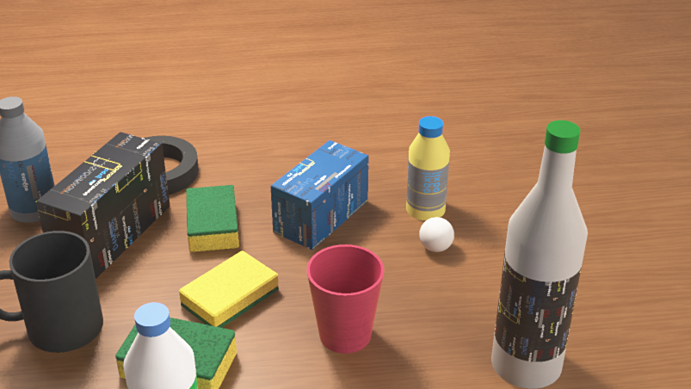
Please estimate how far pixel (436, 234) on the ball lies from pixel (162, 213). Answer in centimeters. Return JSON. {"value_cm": 36.3}
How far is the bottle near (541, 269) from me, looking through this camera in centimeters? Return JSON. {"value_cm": 93.9}
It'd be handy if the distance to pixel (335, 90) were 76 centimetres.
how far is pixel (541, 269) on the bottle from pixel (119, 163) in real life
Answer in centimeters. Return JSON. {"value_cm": 54.2}
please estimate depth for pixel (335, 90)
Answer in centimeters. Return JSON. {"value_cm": 153.3}
